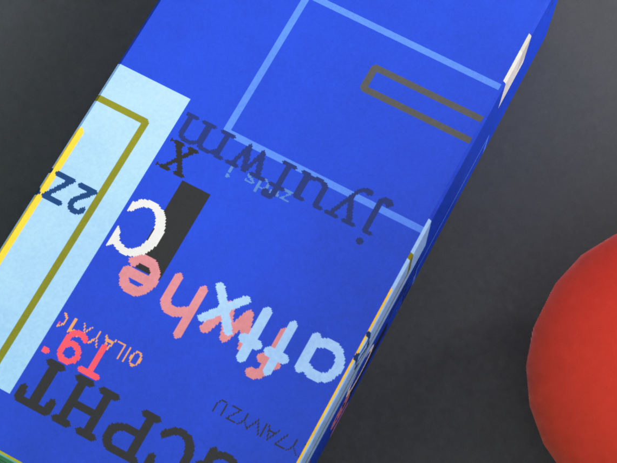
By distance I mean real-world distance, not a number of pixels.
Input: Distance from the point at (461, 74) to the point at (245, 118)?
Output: Approximately 0.055 m
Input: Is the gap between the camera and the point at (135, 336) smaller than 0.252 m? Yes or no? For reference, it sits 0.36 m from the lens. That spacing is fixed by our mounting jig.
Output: No
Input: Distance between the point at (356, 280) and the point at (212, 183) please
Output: Approximately 0.042 m
